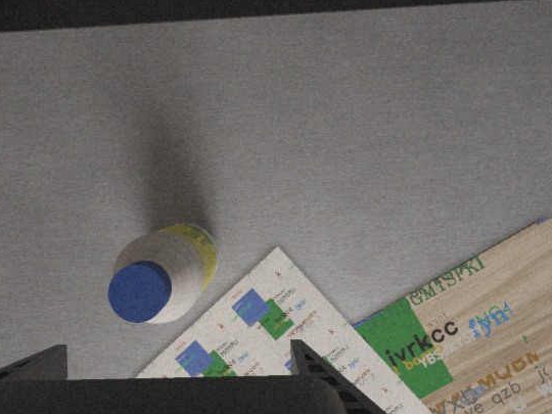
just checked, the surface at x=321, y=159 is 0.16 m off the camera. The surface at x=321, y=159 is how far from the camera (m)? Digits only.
0.16
